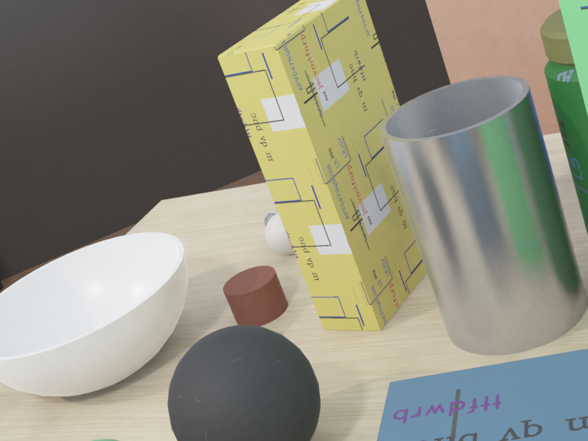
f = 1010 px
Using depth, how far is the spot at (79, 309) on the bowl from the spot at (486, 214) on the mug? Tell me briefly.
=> Around 30.6 centimetres, point to point.
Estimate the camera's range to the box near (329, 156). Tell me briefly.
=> Roughly 49.7 centimetres.
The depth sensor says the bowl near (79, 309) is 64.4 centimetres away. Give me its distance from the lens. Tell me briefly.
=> From what you told me, 64.4 centimetres.
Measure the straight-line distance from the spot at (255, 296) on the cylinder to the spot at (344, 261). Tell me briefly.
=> 7.8 centimetres
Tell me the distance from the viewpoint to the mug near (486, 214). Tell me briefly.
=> Depth: 43.9 centimetres.
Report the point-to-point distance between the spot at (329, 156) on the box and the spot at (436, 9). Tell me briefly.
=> I get 150.6 centimetres.
